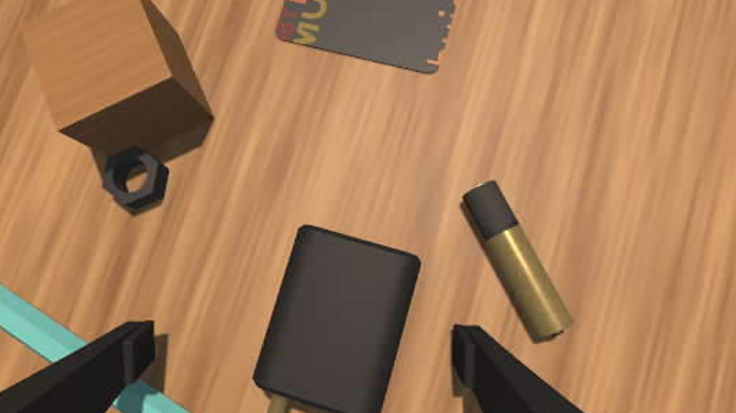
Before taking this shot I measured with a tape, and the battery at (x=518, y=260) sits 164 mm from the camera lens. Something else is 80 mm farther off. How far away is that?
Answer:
244 mm
